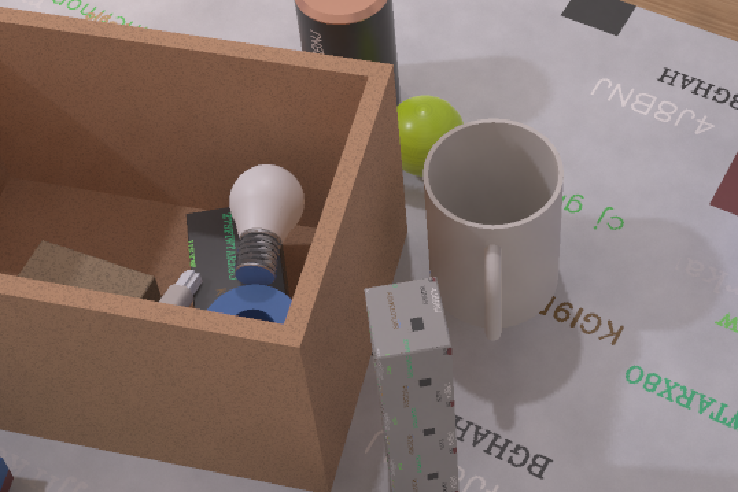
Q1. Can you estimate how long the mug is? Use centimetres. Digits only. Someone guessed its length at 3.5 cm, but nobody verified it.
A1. 13.8

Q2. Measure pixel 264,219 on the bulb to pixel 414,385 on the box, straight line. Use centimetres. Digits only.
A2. 18.4

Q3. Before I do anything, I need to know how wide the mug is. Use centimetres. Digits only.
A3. 8.2

